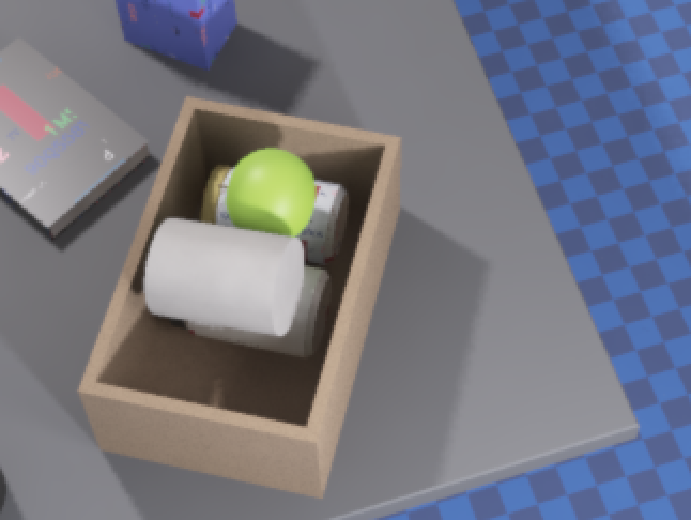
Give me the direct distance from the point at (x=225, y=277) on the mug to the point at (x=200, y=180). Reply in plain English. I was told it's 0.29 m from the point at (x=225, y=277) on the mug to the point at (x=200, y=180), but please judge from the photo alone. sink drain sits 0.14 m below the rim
Somewhere around 0.24 m.
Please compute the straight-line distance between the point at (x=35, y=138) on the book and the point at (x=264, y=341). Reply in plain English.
Somewhere around 0.33 m.
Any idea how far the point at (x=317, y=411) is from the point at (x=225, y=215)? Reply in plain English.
approx 0.24 m
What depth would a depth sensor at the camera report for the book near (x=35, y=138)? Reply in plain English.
1.59 m or so.
